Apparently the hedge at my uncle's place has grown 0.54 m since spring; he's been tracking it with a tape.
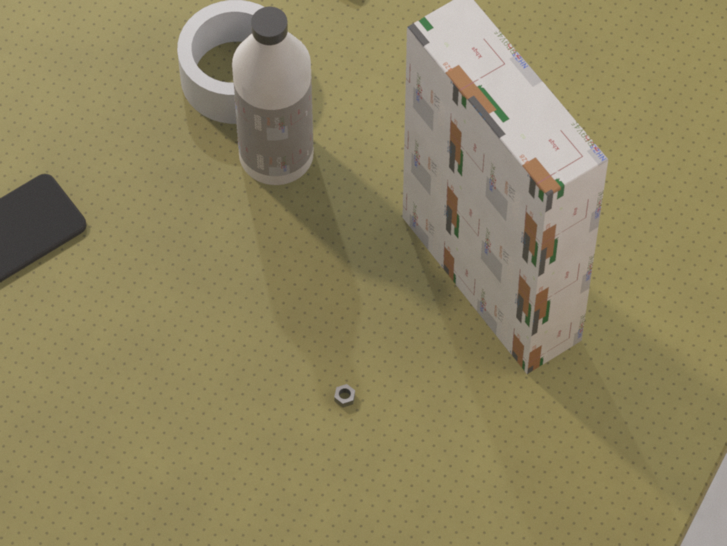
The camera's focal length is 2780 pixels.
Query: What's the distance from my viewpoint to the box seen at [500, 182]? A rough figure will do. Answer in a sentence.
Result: The box seen at [500, 182] sits 2.2 m from the camera.
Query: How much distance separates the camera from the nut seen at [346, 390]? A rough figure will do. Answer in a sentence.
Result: The range from the camera to the nut seen at [346, 390] is 2.4 m.
